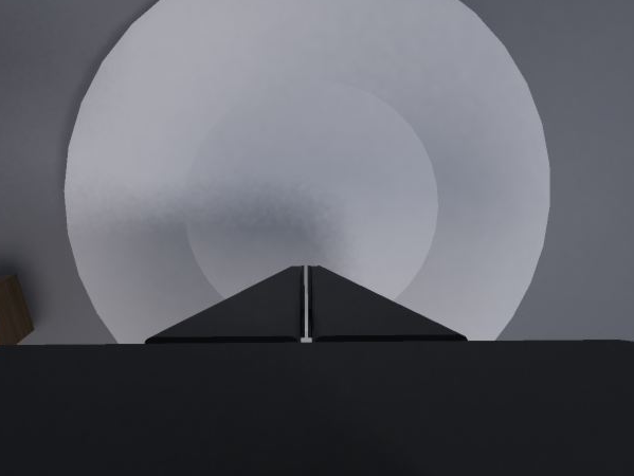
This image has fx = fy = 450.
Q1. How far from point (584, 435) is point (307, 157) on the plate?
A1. ~12.8 centimeters.

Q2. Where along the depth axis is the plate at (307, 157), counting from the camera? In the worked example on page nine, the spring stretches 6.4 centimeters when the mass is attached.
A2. ~16.6 centimeters.

